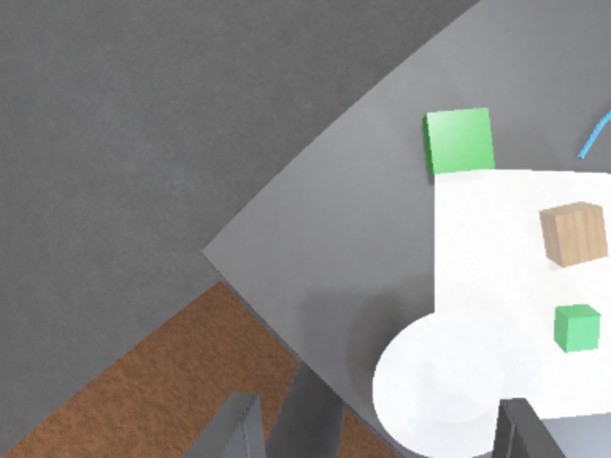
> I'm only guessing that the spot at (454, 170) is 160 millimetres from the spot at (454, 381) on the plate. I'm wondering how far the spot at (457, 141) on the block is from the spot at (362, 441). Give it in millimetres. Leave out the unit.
920
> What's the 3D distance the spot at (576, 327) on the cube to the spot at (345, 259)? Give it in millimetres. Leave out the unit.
196
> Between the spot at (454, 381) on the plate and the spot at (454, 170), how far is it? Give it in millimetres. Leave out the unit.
182
